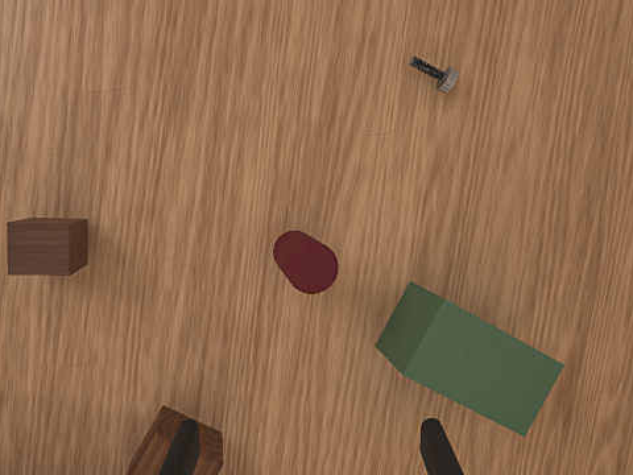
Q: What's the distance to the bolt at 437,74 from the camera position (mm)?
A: approximately 305 millimetres
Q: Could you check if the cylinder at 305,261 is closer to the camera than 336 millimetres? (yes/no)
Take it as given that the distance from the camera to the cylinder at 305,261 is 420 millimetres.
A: no
